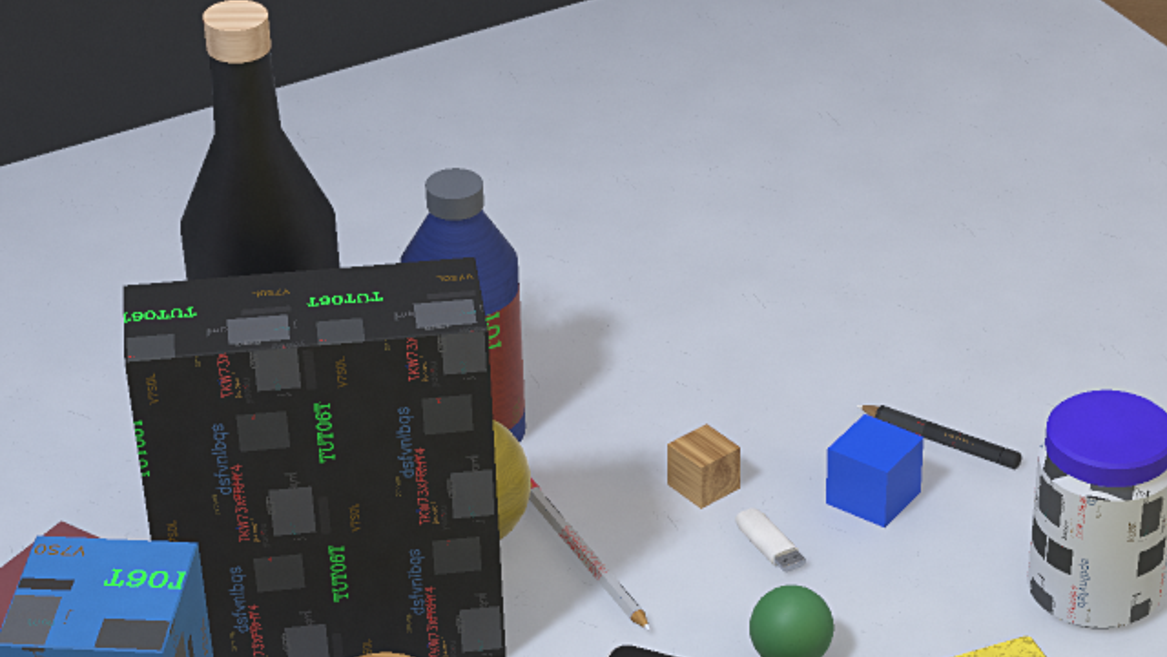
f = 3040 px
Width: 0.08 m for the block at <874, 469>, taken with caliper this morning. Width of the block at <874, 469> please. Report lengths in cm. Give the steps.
True size ≈ 8.0 cm (from the question)
So the width is 8.0 cm.
